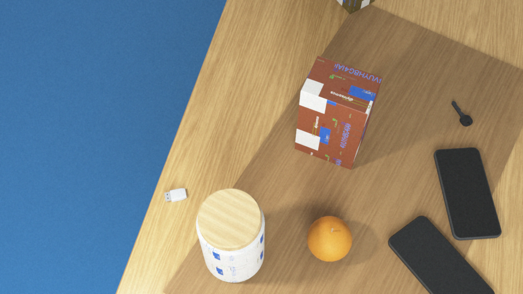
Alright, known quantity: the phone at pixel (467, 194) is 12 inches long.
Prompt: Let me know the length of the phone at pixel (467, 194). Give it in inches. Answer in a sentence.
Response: No need to estimate: it's 12 inches.

